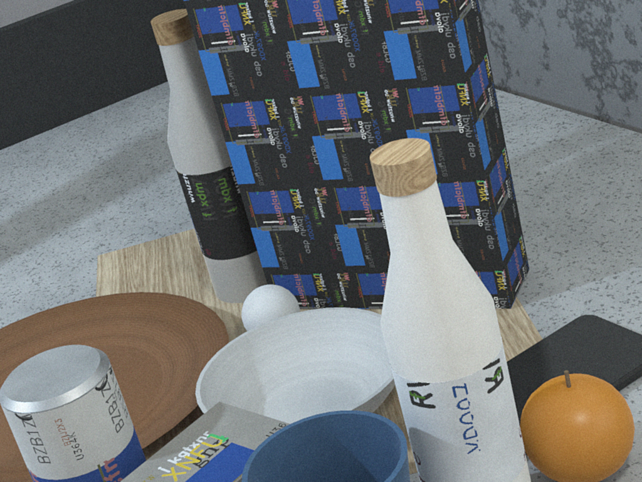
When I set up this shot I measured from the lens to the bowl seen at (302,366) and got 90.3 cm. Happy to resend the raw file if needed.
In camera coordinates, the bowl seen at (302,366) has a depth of 90.3 cm.
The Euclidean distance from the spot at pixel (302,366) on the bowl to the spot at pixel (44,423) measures 23.2 cm.
